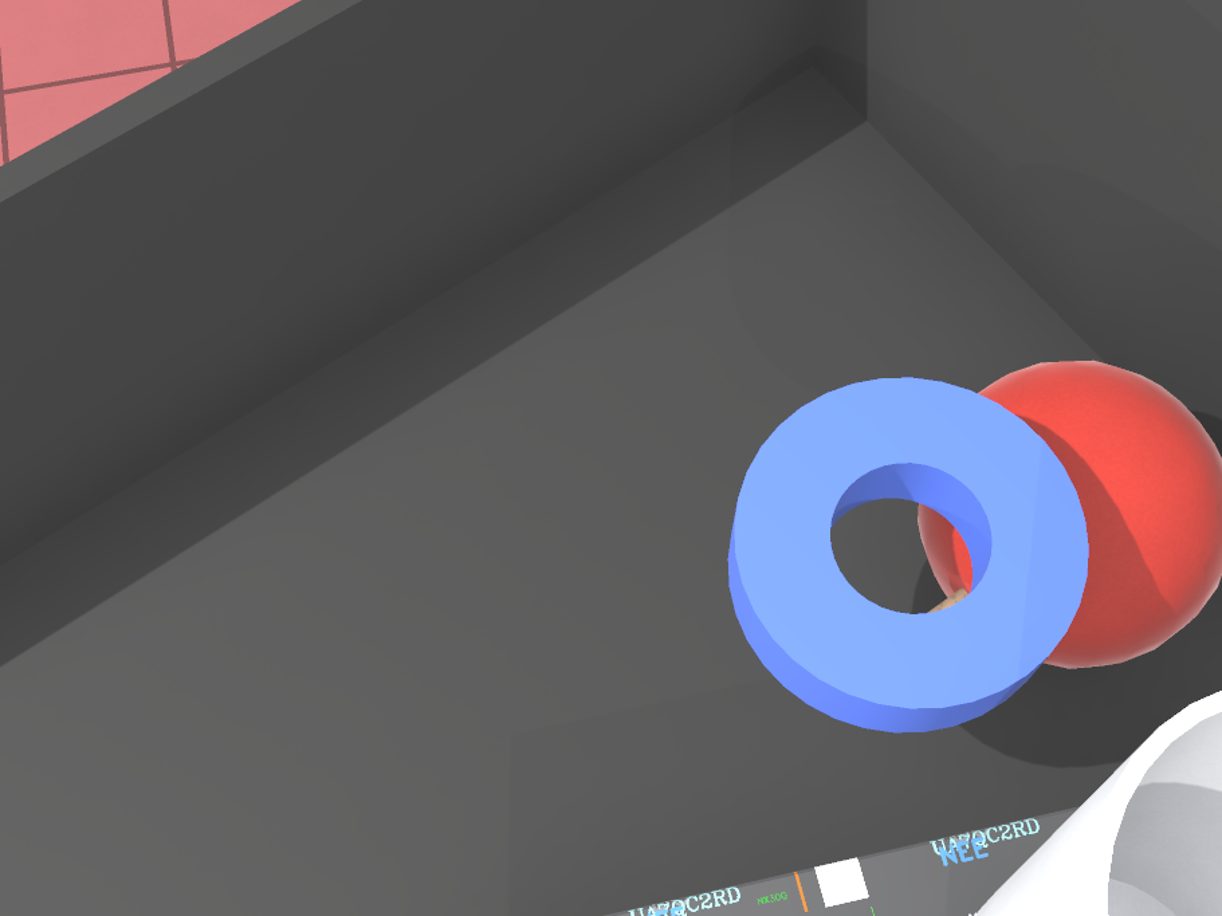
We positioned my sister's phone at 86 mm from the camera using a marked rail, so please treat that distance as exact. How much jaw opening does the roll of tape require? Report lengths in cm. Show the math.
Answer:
Distance from the camera: about 33.4 cm
Edges: (746, 476), (1063, 634)
Size in the image = sqrt((1063 - 746)^2 + (634 - 476)^2) = 354 px
Focal length: about 1690 px
True size = distance from the camera * size in the image / focal length = 33.4 * 354 / 1690 = 7.0 cm
